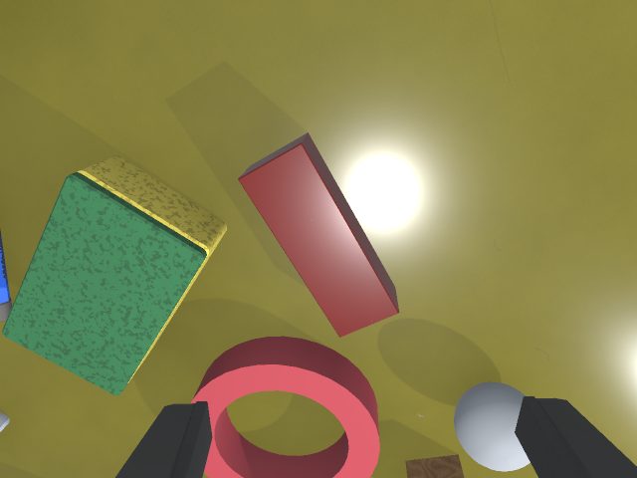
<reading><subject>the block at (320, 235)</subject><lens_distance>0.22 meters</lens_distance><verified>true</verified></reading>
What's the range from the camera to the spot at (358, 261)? 0.224 meters
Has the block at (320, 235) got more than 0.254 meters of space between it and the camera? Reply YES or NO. NO
